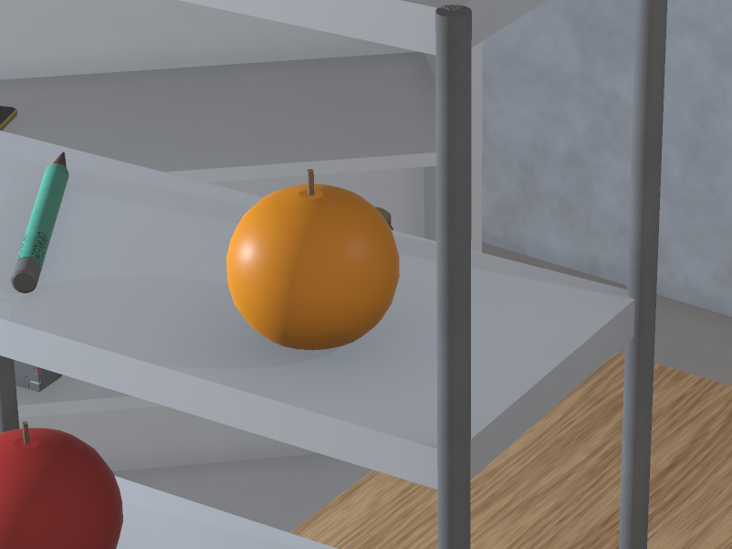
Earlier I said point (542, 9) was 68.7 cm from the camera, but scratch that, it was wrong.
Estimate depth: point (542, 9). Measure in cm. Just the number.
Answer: 384.5
